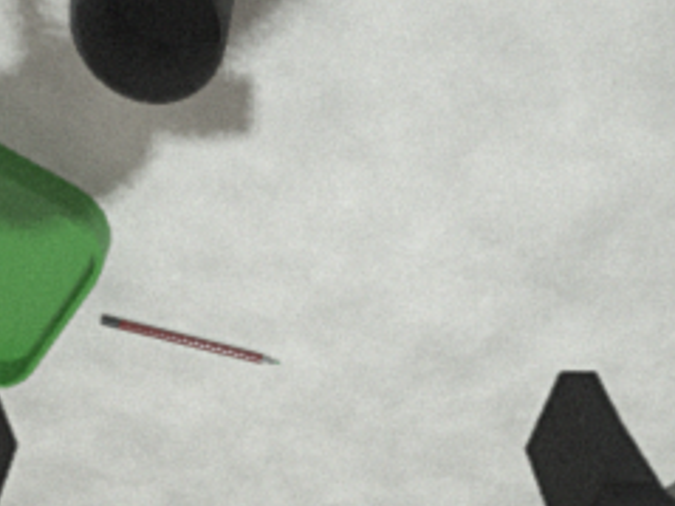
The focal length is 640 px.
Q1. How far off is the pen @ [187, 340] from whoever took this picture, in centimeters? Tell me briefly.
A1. Approximately 47.5 centimeters.

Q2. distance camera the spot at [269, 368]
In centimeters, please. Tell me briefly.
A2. Close to 50.9 centimeters.

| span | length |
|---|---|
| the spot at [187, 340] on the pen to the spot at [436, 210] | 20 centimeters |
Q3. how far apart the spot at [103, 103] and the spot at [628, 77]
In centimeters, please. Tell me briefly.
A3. Straight line: 29.3 centimeters.

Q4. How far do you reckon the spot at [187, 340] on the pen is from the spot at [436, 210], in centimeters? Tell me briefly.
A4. Straight line: 20 centimeters.

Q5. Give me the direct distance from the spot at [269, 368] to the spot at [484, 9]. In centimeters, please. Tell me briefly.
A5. 29.2 centimeters

